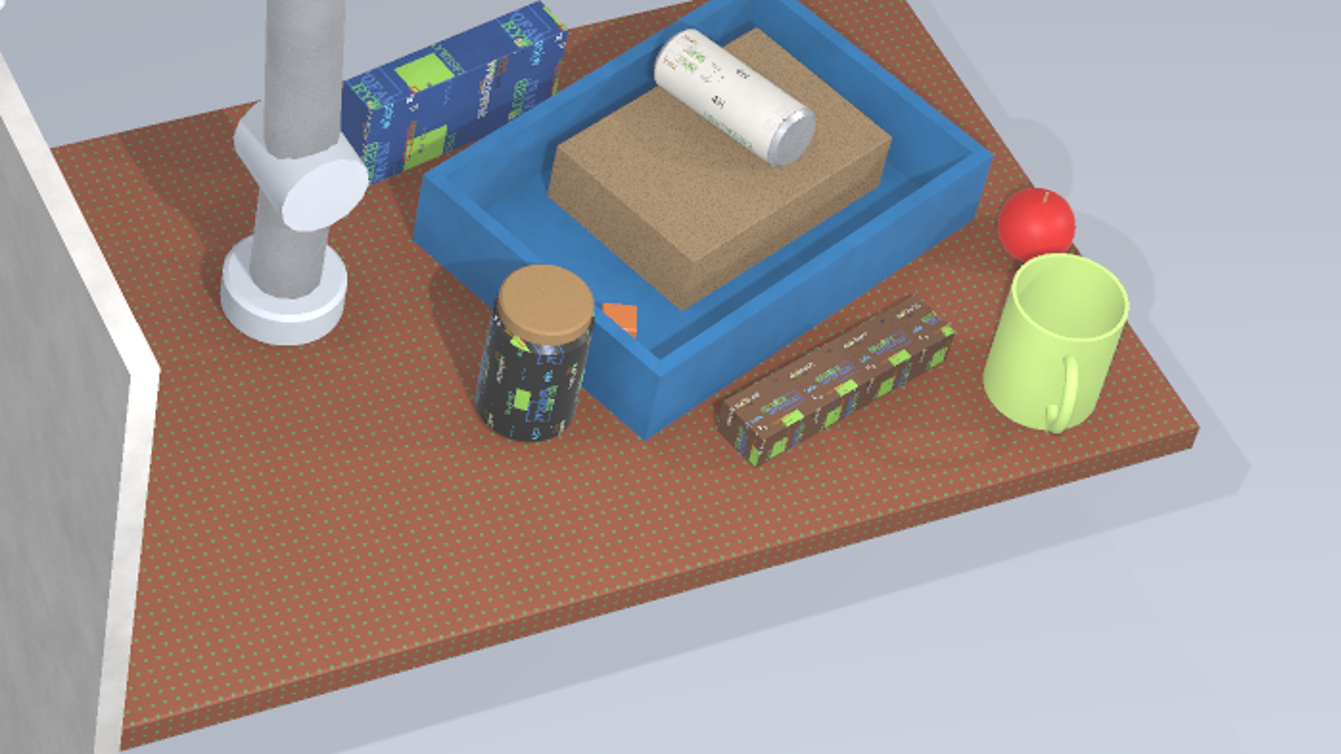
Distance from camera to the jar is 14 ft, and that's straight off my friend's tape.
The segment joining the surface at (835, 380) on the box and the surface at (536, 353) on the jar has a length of 1 ft.
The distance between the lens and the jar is 14 ft.
